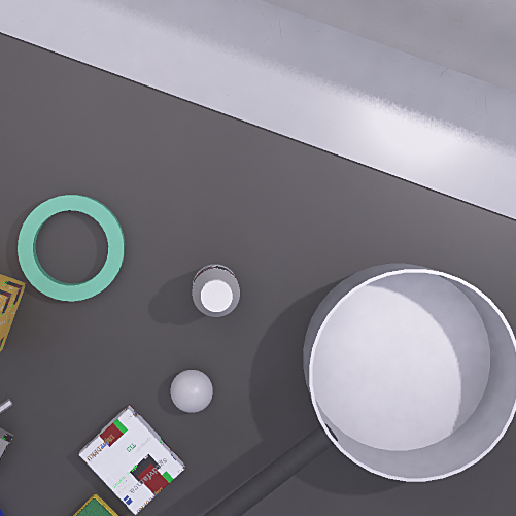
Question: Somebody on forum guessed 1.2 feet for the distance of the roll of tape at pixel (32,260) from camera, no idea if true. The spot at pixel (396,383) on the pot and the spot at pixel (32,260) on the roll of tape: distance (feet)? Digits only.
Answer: 1.3

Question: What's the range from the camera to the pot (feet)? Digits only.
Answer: 4.7

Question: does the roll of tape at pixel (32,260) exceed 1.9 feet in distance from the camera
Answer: Yes.

